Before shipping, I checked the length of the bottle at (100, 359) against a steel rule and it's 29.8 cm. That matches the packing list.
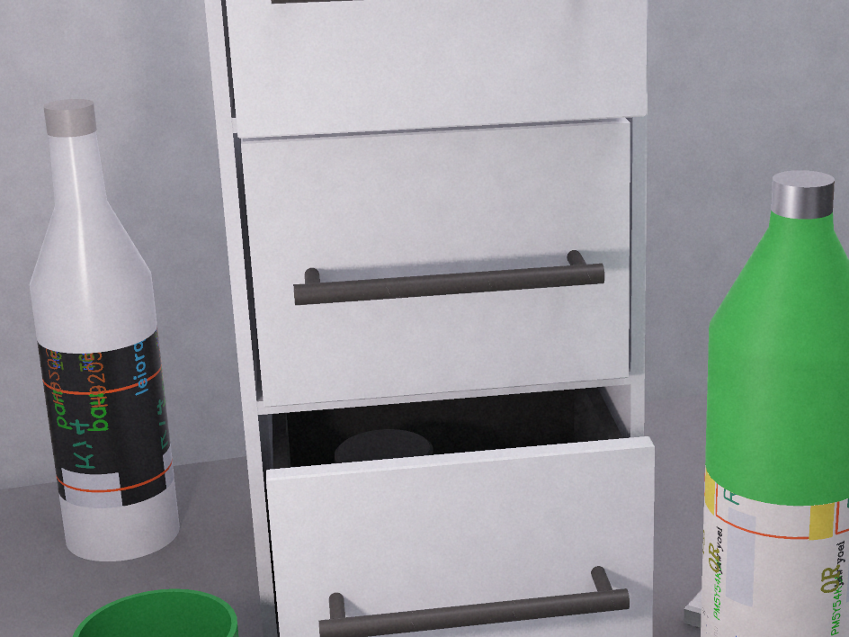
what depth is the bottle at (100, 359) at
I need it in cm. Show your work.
Actual size: about 29.8 cm (your figure)
Endpoints: (67, 99), (125, 559)
Size in pixels = sqrt((125 - 67)^2 + (559 - 99)^2) = 464 px
Focal length: about 1560 px
Depth = focal length * actual size / size in pixels = 1560 * 29.8 / 464 = 100.2 cm
